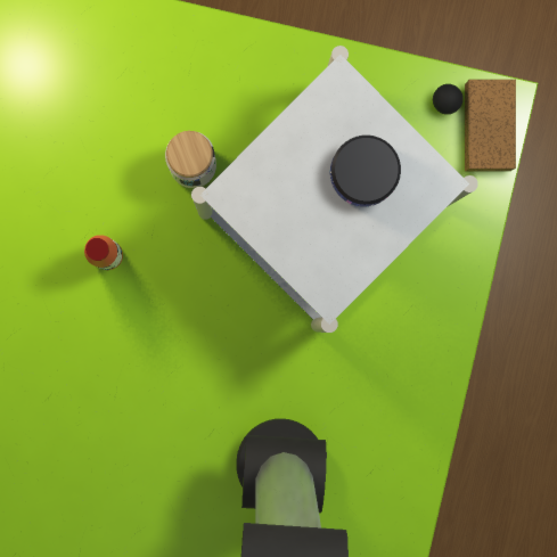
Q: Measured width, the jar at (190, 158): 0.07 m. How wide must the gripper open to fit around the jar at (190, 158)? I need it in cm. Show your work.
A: Real size = 7.0 cm (given)
So the width is 7.0 cm.
